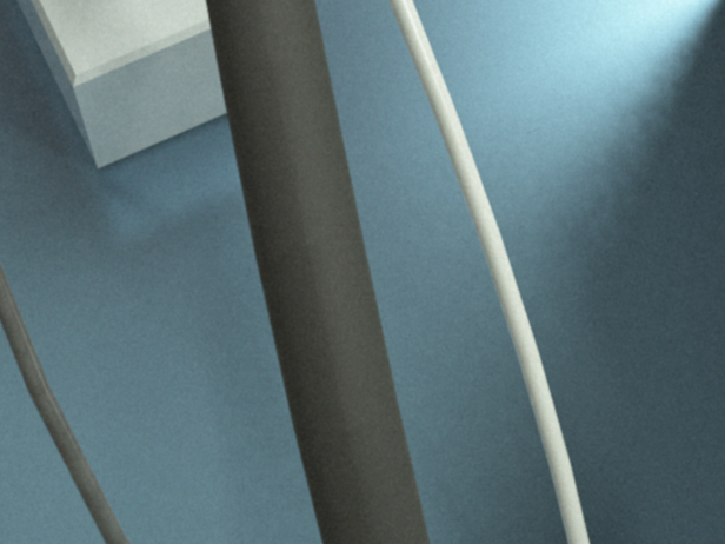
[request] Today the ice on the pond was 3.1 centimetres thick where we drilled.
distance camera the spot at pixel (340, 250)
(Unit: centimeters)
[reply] Its depth is about 20.1 cm.
